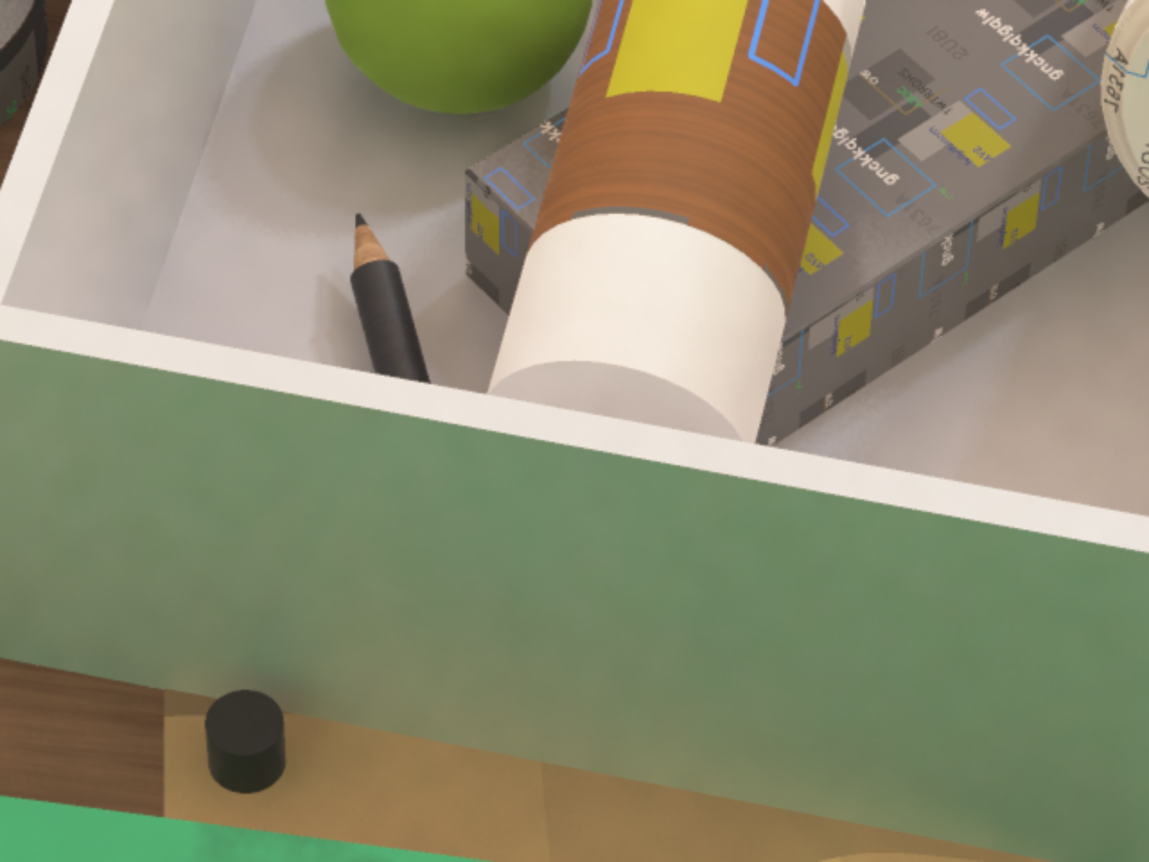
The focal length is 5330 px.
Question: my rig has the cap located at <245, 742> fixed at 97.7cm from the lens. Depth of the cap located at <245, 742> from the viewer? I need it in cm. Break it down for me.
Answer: Depth ≈ 97.7 cm (given)
No estimate is needed, so the answer is 97.7 cm.
